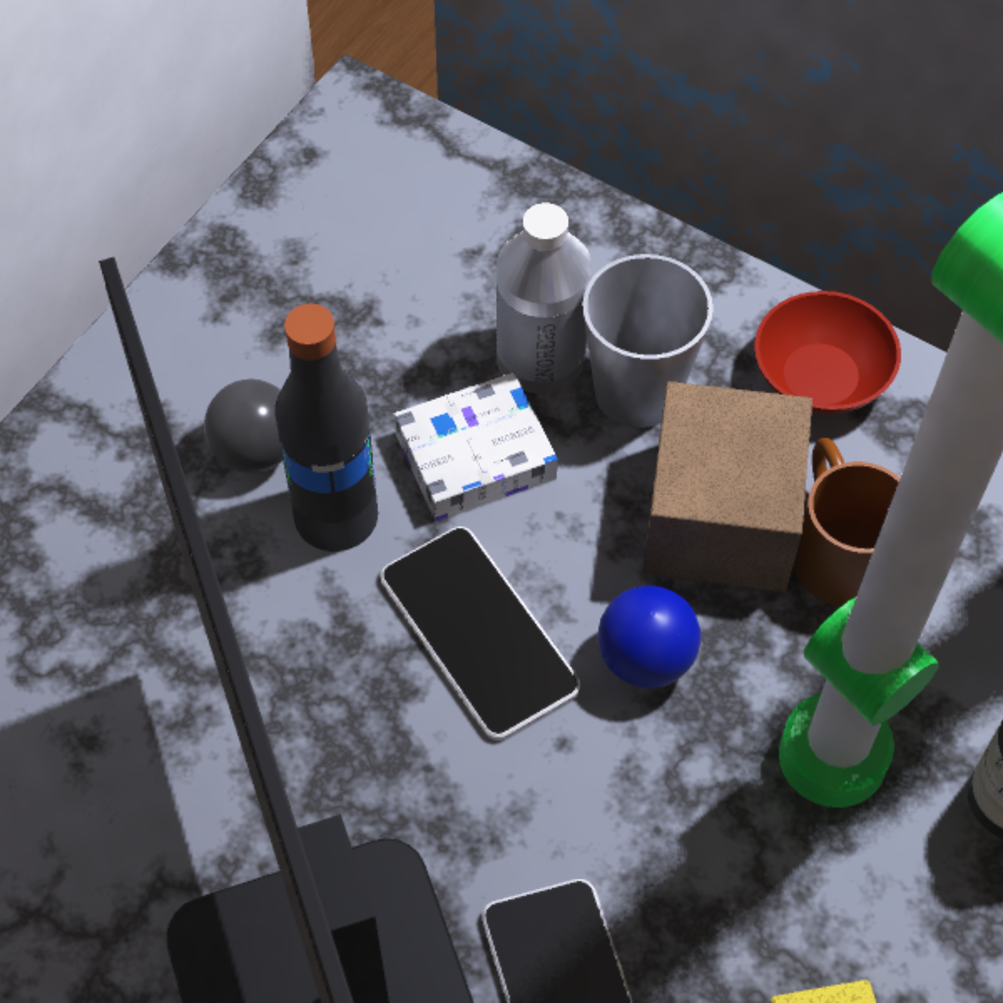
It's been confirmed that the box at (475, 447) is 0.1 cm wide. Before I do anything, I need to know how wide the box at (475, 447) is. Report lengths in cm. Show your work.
0.1 cm can't be right, so I'll go by the picture.
Depth: about 135.4 cm
Edge pixels: (411, 468), (539, 423)
Apparent size = sqrt((539 - 411)^2 + (468 - 423)^2) = 136 px
Focal length: about 1930 px
Real size = depth * apparent size / focal length = 135.4 * 136 / 1930 = 9.5 cm
